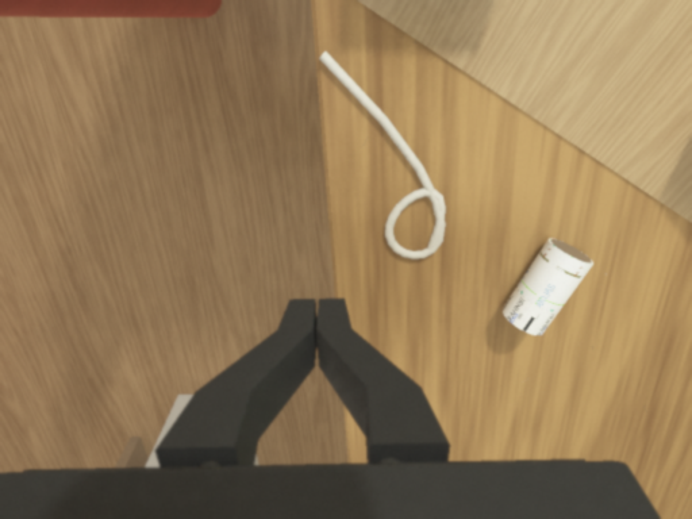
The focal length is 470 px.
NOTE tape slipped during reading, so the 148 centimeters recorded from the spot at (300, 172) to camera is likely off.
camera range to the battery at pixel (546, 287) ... 25 centimeters
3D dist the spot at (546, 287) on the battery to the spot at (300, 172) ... 97 centimeters
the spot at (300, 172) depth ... 117 centimeters
